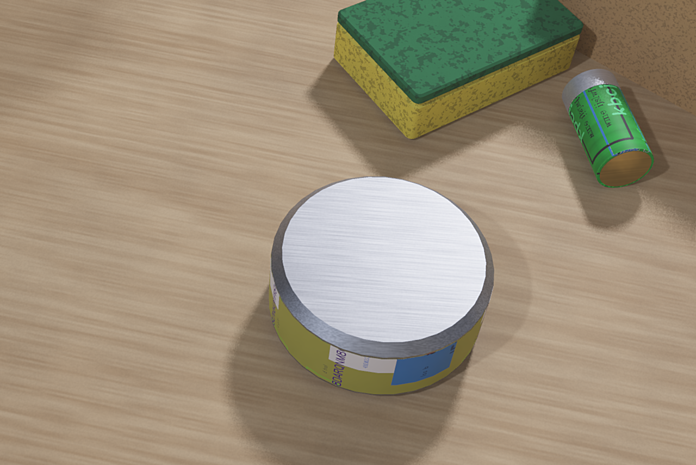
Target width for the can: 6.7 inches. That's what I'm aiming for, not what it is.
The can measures 3.2 inches across.
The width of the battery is 1 inch.
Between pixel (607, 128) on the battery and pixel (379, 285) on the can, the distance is 5.6 inches.
